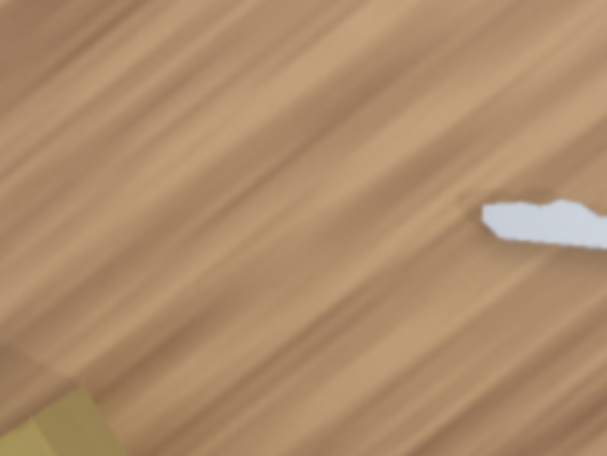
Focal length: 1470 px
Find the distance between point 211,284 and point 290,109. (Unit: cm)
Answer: 3 cm.
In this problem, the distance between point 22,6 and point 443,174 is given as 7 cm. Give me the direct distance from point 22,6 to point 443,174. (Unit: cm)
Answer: 7 cm.
